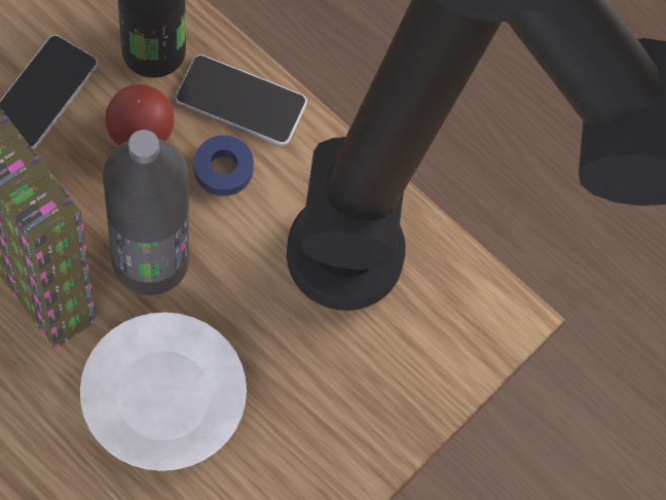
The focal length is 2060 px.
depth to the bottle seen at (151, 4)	2.26 metres.
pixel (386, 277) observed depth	2.31 metres.
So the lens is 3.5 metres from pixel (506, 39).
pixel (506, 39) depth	3.5 metres.
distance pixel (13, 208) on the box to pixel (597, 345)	1.49 metres.
